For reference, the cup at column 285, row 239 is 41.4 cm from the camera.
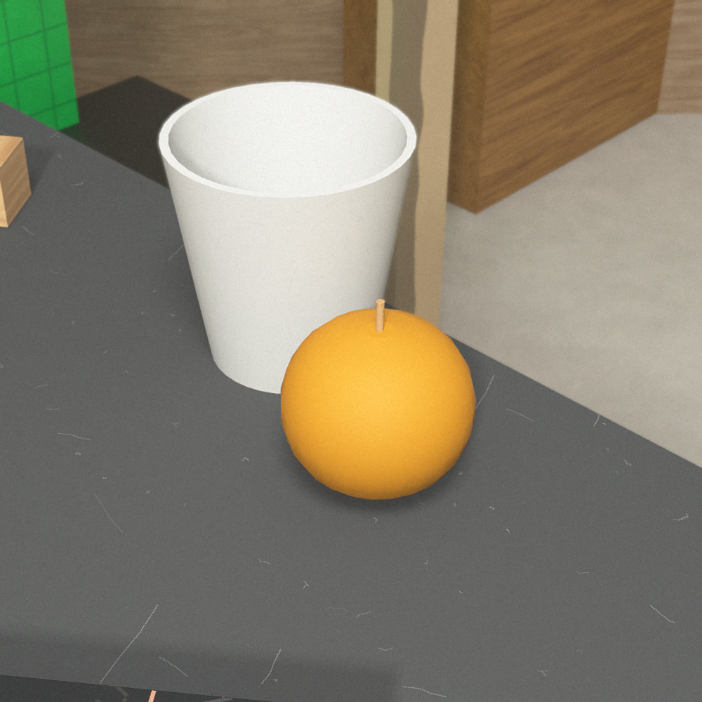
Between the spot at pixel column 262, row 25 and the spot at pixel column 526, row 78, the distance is 54.9 cm.
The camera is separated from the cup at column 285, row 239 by 41.4 cm.
